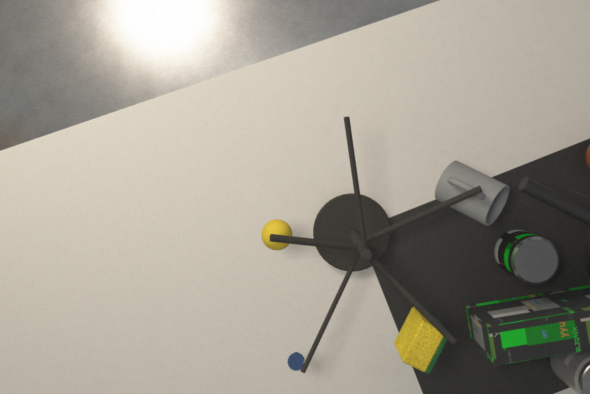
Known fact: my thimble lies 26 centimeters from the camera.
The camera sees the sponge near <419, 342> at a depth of 102.8 centimeters.
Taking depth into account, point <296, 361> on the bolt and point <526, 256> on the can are 38.8 centimeters apart.
